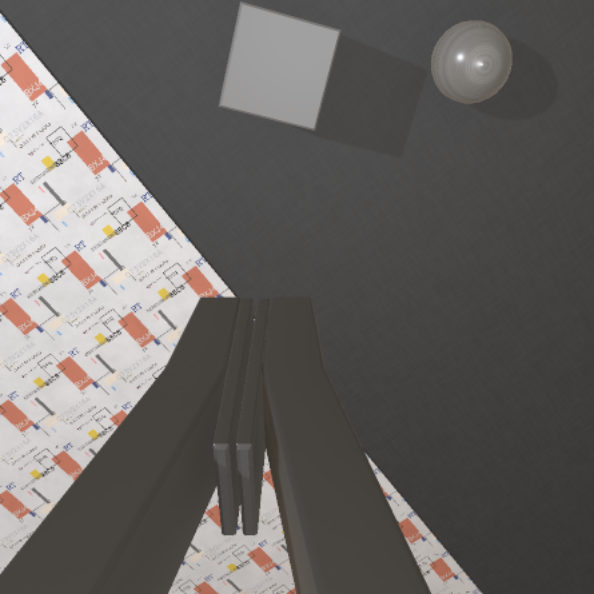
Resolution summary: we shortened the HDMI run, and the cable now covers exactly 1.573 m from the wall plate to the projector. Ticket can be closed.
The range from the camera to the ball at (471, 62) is 0.338 m.
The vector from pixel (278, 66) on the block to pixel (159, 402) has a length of 0.268 m.
